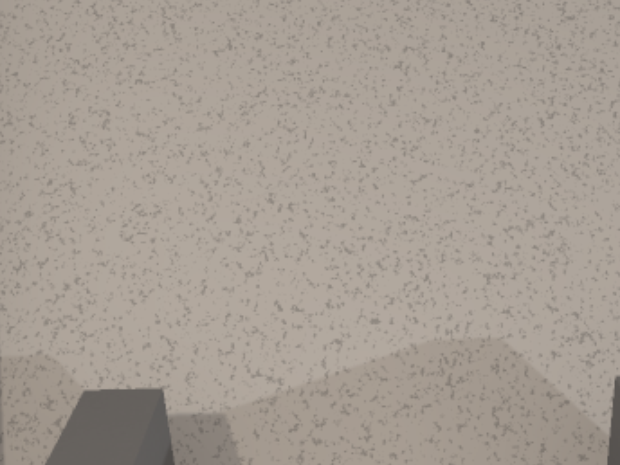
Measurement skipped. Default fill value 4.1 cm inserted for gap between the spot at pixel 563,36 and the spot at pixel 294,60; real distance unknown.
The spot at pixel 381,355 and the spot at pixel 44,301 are 6.9 cm apart.
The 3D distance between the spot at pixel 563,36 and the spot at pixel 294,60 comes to 6.4 cm.
